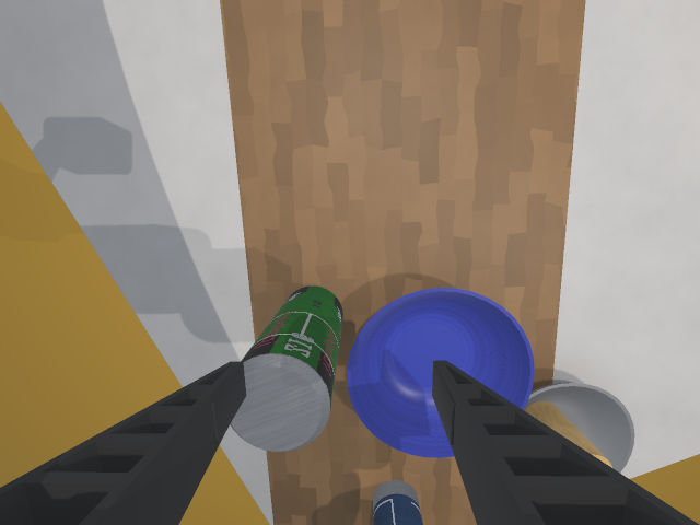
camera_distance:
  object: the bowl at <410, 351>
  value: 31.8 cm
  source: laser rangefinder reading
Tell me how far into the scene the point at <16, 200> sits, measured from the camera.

118.4 cm

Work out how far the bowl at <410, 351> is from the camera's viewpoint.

31.8 cm

